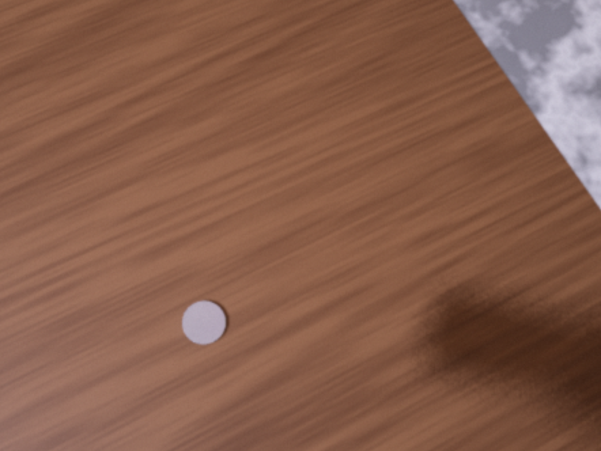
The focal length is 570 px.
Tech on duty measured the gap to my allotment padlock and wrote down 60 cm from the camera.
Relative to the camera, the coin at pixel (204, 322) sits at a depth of 24.9 cm.
